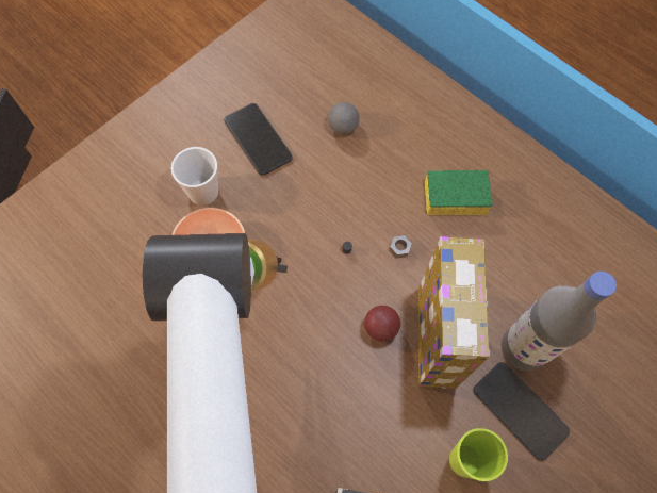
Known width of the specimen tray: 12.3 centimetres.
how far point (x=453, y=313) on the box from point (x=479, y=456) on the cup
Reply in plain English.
approx 26.6 centimetres
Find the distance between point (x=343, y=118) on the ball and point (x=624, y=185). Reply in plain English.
About 53.3 centimetres.
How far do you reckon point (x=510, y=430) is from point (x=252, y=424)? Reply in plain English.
Looks like 38.8 centimetres.
